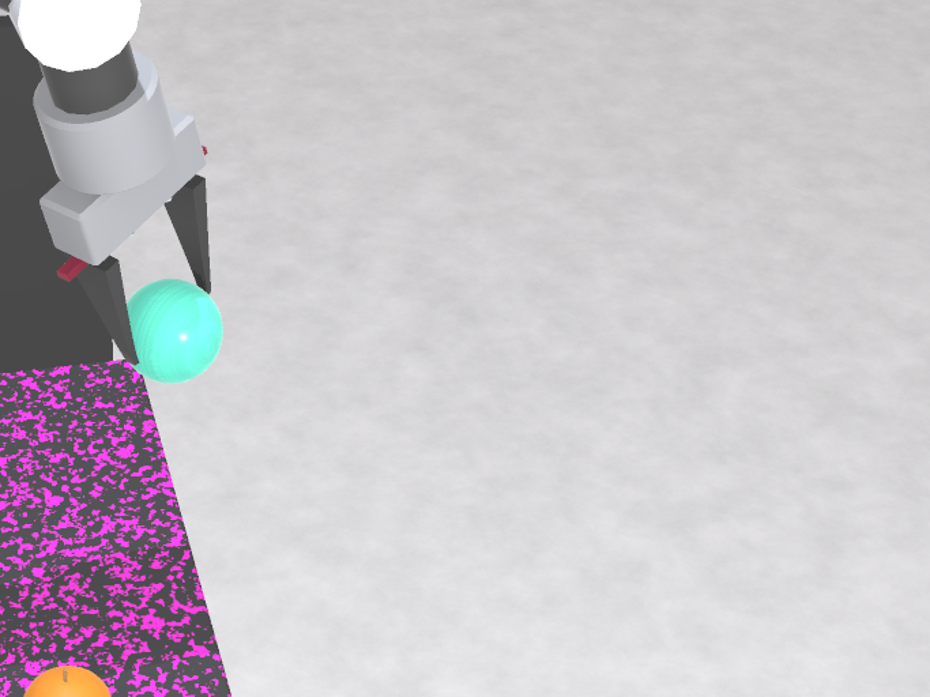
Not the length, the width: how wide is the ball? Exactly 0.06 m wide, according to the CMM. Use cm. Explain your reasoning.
Physical size ≈ 6.0 cm (your figure)
No estimate is needed, so the answer is 6.0 cm.
